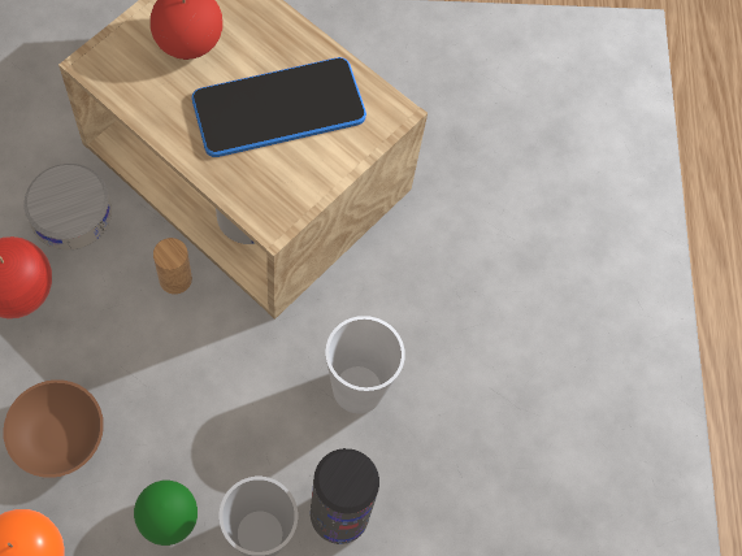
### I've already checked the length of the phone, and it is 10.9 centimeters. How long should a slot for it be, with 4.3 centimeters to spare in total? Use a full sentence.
Going by the figure you gave, it's 15.2 centimeters.

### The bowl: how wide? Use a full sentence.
The bowl measures 6.6 centimeters across.

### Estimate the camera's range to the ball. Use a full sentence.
The camera sees the ball at a depth of 73.2 centimeters.

